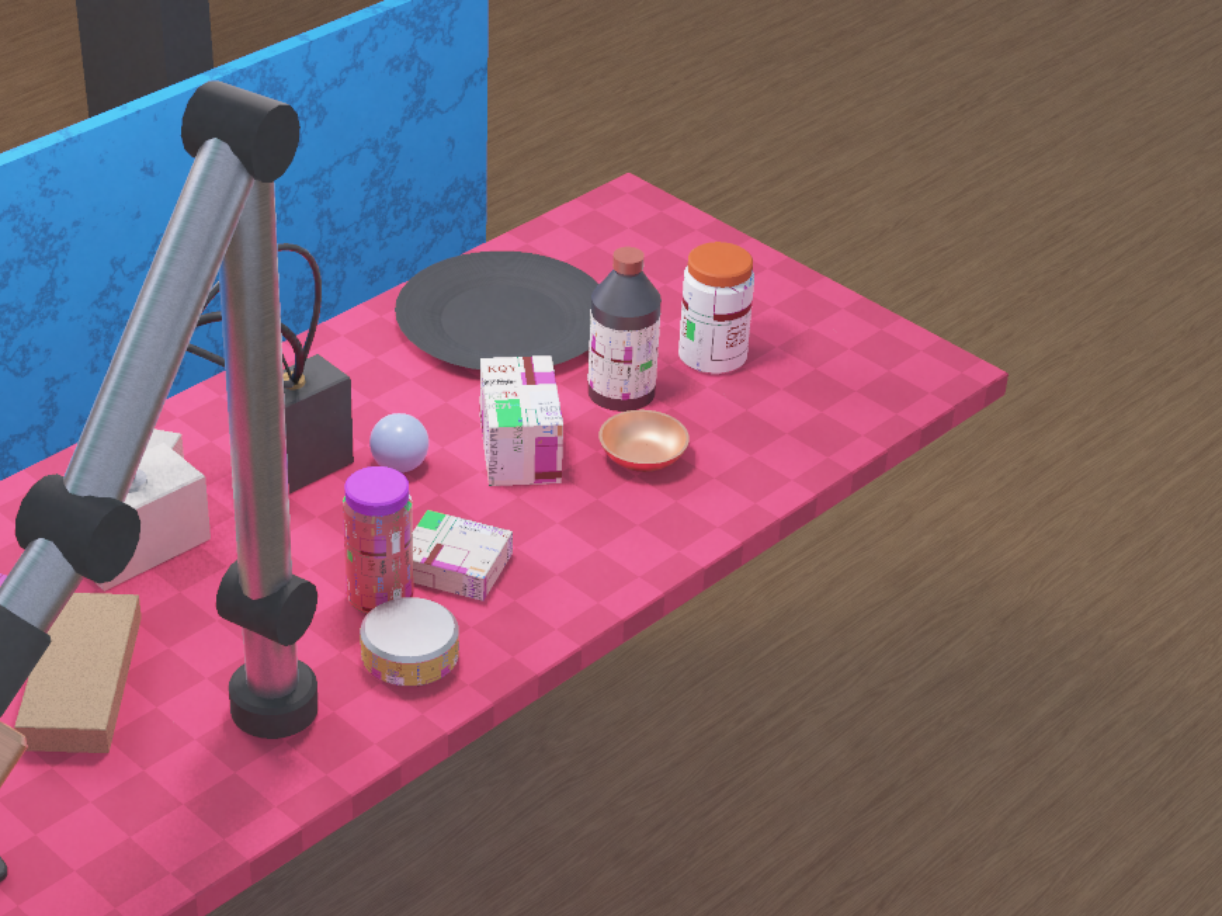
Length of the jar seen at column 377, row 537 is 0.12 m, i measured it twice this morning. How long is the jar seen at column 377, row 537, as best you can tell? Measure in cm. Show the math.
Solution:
Actual size = 12.0 cm, as given
Answer: 12.0 cm
